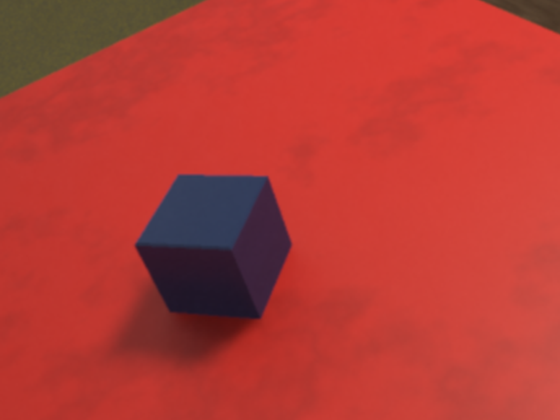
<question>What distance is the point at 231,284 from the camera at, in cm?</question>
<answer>26.6</answer>
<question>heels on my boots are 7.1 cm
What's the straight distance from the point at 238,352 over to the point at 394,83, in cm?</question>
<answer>15.4</answer>
